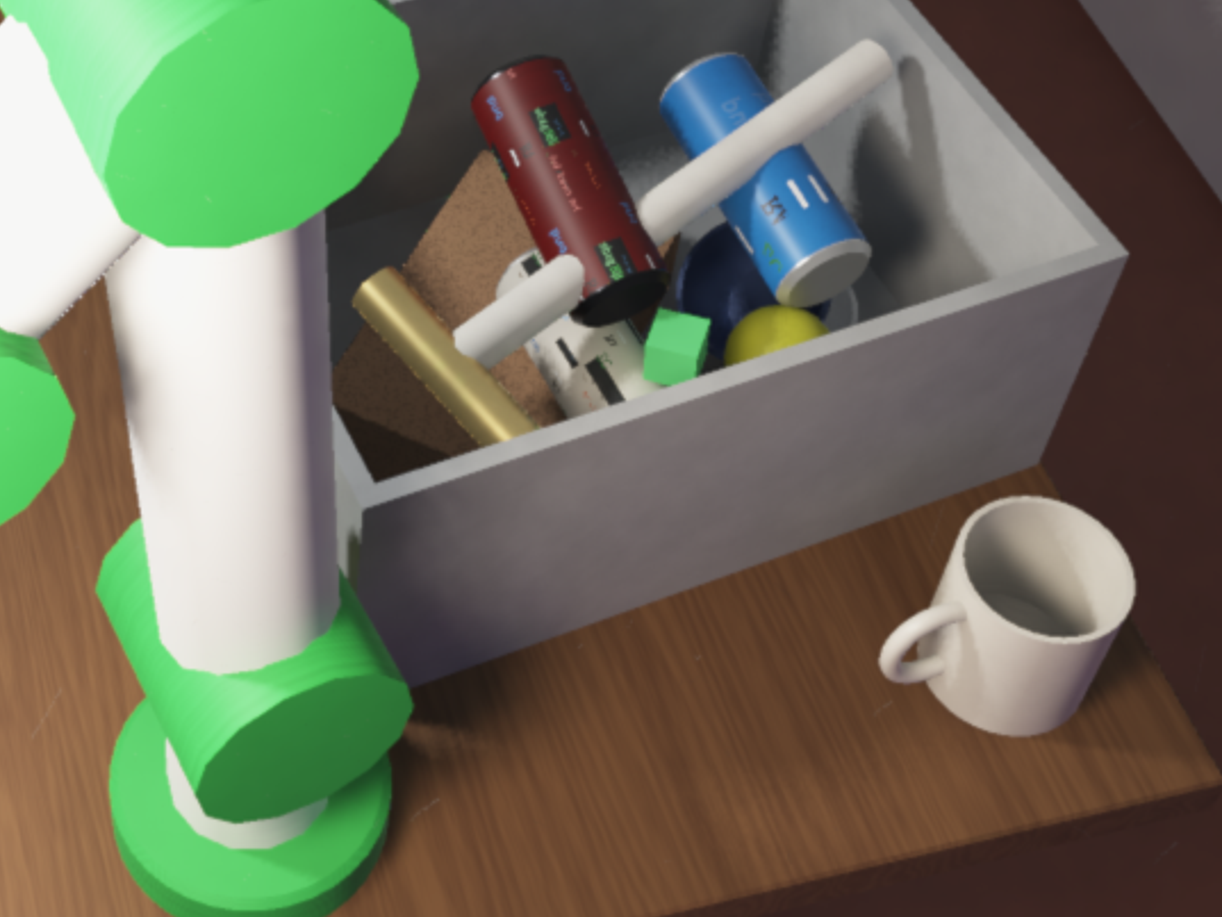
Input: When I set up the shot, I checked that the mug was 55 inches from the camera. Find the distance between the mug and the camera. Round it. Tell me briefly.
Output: It's 55 inches, as stated.
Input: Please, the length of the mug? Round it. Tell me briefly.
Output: It's 5 inches long.
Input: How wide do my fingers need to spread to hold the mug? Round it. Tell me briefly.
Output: 4 inches wide.
